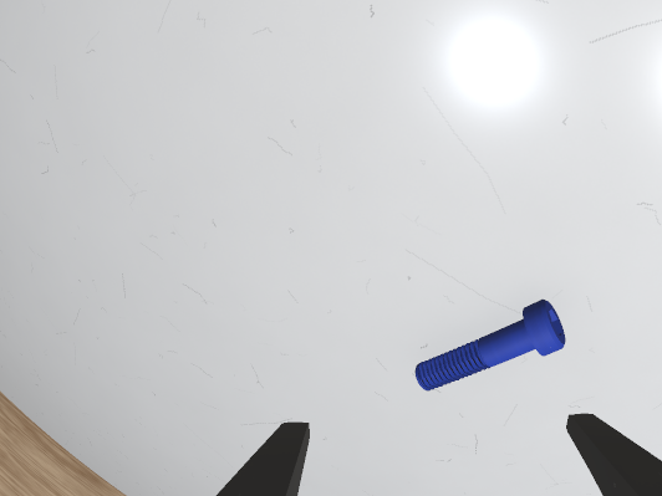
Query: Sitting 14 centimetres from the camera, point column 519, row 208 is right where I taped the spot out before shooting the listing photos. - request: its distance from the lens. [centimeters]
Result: 14 centimetres.
